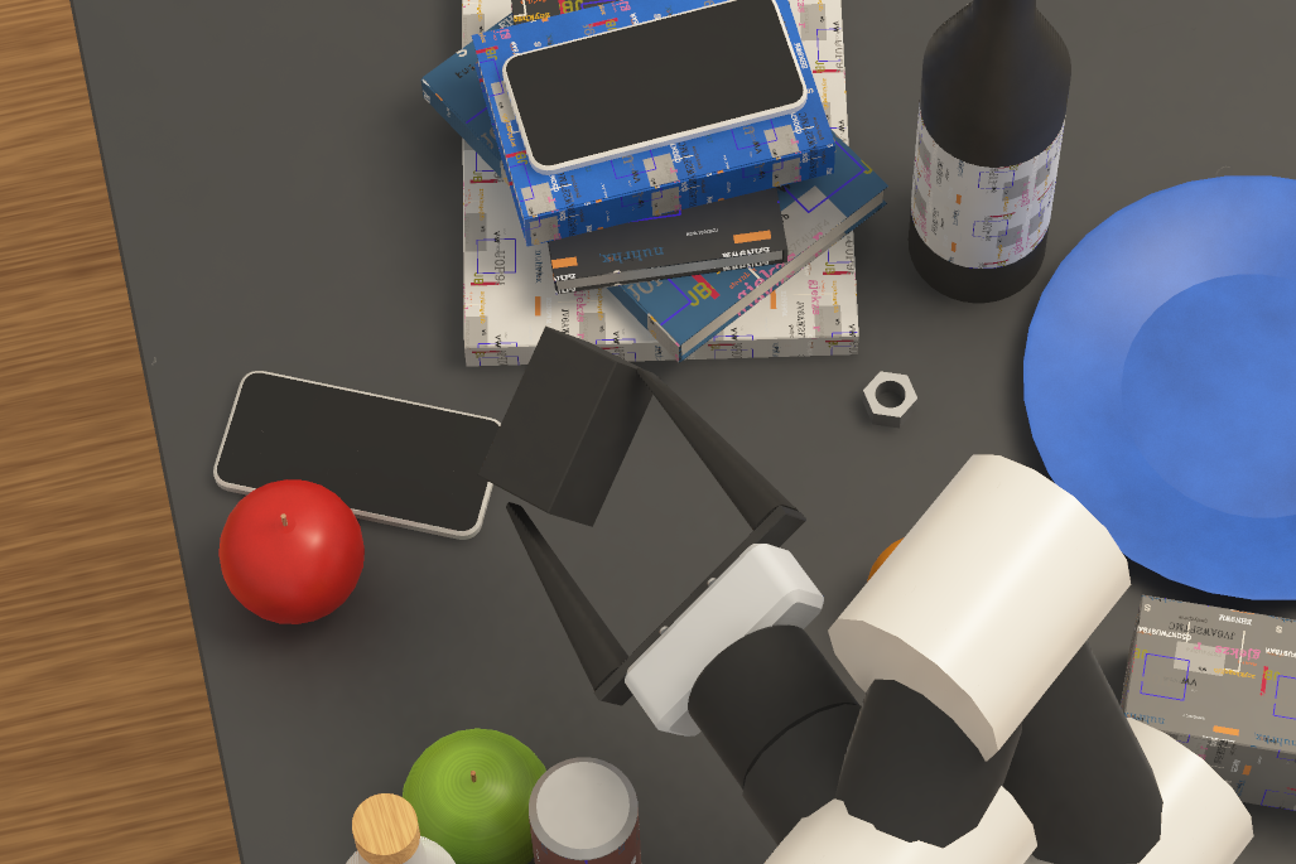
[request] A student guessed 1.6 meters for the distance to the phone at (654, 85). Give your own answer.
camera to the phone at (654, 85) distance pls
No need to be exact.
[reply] 2.2 meters
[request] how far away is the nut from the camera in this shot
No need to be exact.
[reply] 2.2 meters
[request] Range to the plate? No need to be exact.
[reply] 2.2 meters
